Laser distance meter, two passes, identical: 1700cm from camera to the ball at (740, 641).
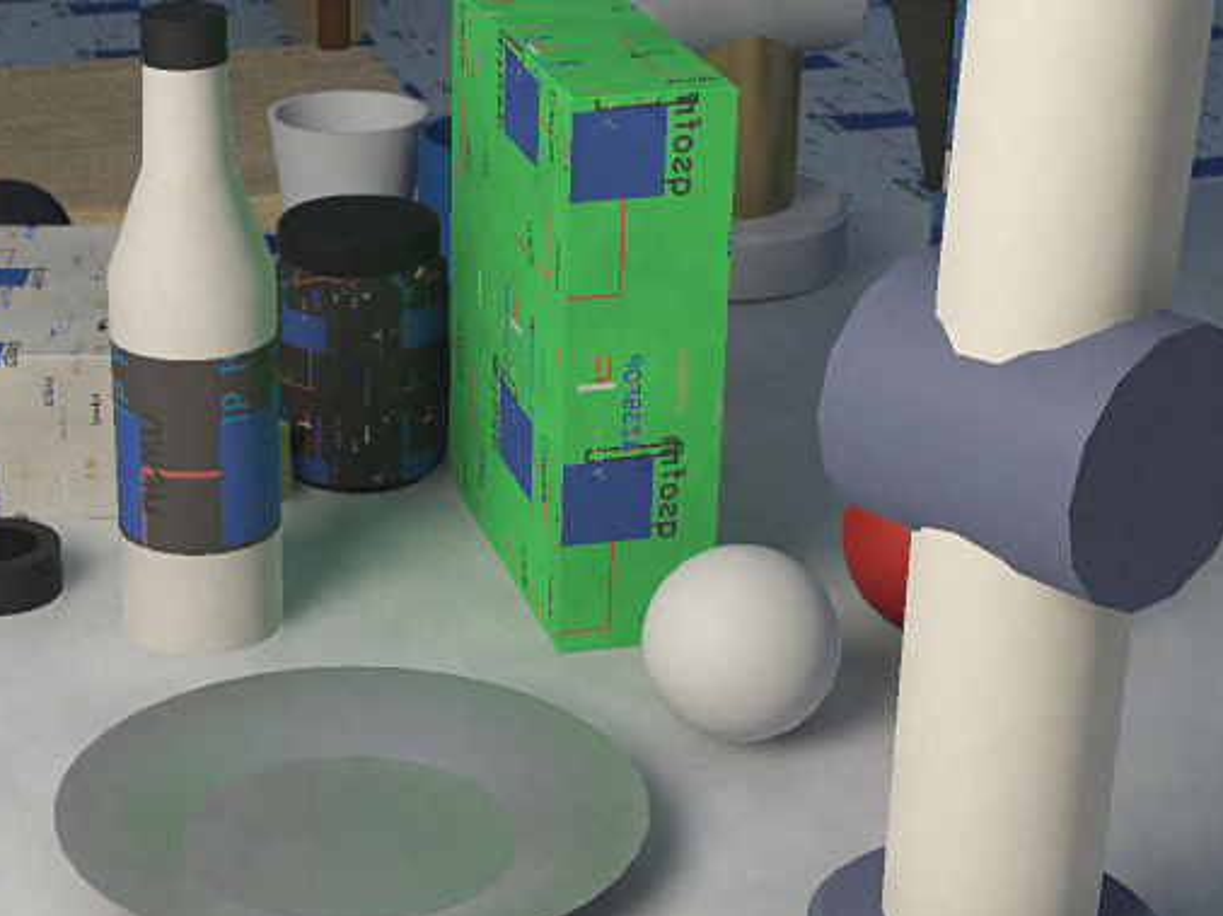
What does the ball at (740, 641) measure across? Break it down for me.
1700cm can't be right, so I'll go by the picture.
Depth ~ 95.9 cm
Opposite edges: (644, 642), (839, 642)
Size in pixels = 839 - 644 = 195 px
Focal length ~ 2880 px
Actual size = depth * size in pixels / focal length = 95.9 * 195 / 2880 = 6.5 cm
